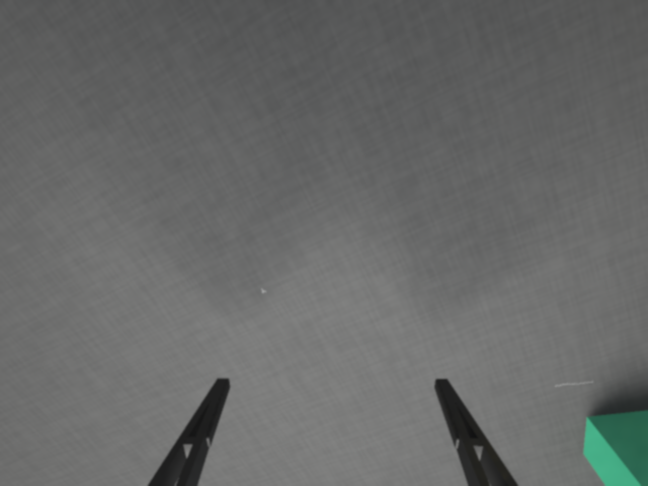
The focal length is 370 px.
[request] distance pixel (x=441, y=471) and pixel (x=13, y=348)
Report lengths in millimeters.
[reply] 217
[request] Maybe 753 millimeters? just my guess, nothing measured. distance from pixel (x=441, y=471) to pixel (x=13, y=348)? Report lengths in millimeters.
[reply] 217
